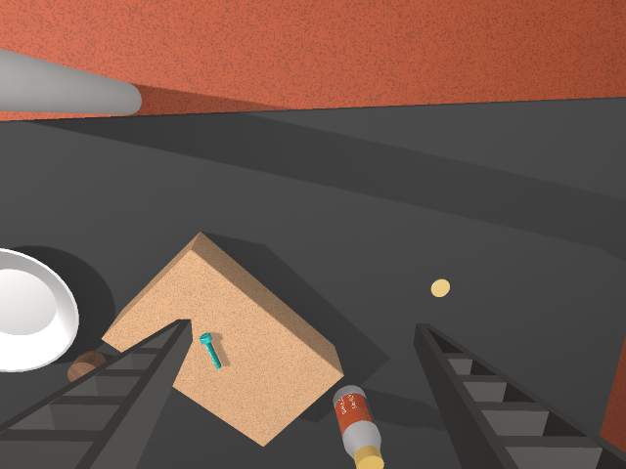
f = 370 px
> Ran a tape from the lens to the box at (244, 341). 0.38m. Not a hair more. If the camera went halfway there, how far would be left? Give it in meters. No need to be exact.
0.19m
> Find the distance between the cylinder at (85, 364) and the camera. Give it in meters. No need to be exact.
0.4m
